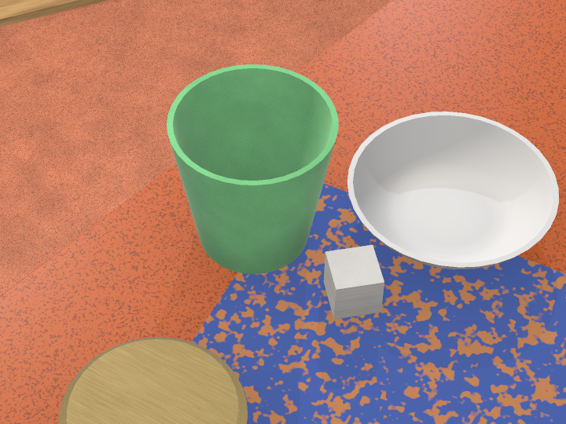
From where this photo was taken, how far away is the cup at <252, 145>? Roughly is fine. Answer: ~69 cm
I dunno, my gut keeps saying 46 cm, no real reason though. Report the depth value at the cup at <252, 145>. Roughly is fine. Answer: ~69 cm
